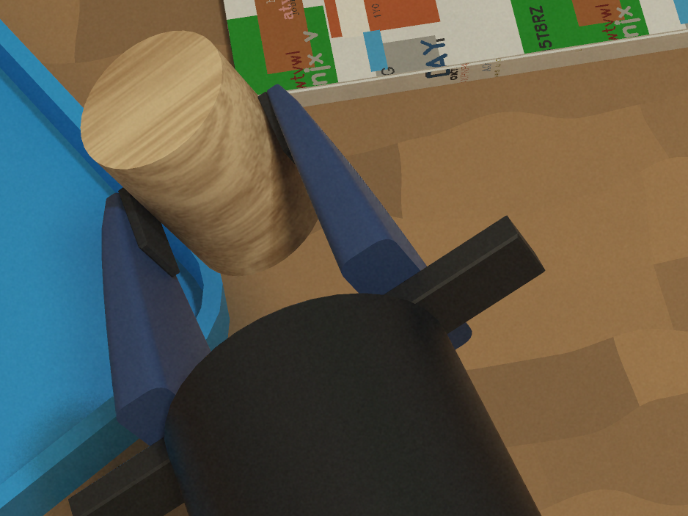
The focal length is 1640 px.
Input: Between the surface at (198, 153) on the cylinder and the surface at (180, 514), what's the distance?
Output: 282 millimeters
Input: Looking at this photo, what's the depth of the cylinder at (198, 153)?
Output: 337 millimeters
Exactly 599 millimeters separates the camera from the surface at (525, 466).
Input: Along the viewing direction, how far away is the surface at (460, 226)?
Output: 641 millimeters
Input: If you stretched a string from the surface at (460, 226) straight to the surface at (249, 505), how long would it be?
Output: 374 millimeters
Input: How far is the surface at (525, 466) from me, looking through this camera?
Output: 599 millimeters
